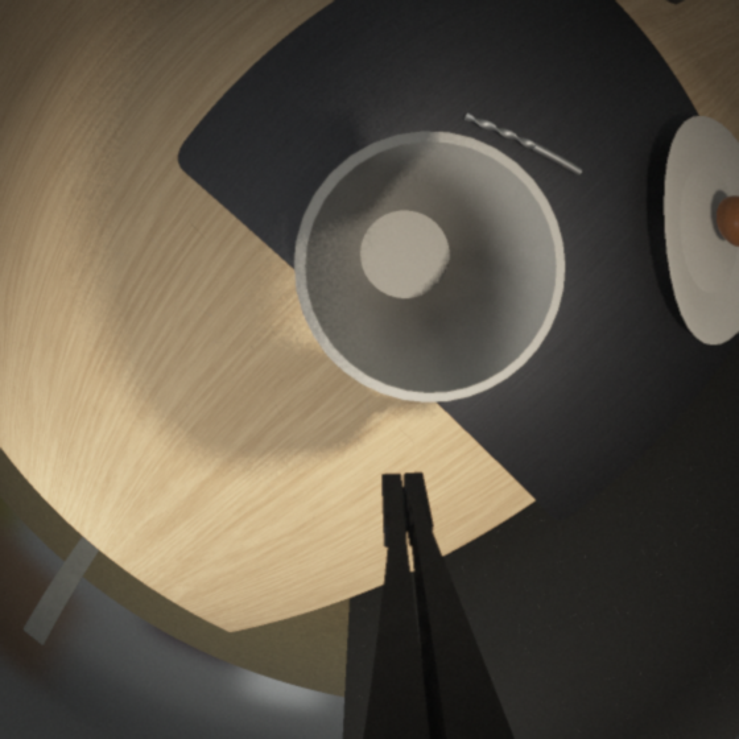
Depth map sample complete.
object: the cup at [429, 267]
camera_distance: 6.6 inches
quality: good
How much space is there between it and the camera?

6.6 inches

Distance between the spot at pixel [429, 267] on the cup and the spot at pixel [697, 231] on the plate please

8.9 inches

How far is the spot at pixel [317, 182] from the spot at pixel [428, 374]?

4.8 inches

